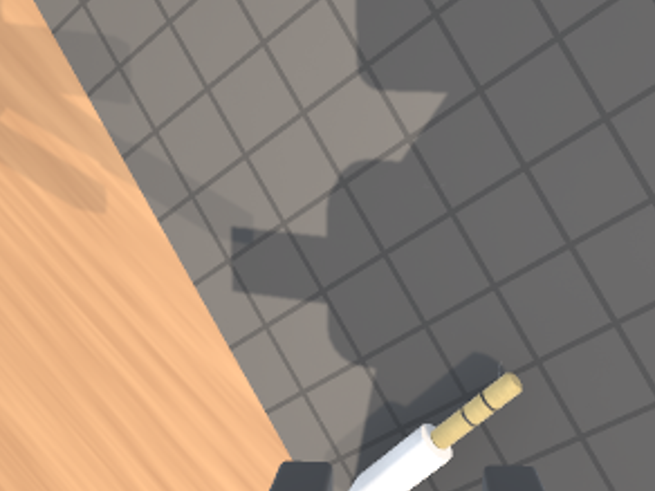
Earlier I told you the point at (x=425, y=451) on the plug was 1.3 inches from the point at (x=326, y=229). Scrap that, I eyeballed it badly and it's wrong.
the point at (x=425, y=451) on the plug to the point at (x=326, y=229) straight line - 2.7 inches
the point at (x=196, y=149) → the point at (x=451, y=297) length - 3.6 inches
